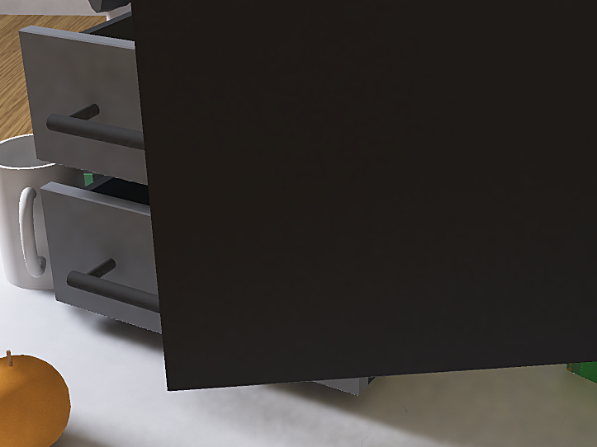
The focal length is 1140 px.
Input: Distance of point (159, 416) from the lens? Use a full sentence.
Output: The distance between the lens and point (159, 416) is 72.6 cm.
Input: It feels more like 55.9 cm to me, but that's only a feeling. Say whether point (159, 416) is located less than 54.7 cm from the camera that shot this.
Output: No
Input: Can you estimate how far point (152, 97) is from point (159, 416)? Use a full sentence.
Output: A straight line from point (159, 416) to point (152, 97) would be 32.2 cm long.
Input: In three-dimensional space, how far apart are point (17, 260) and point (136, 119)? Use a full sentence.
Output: The segment joining point (17, 260) and point (136, 119) has a length of 21.6 cm.
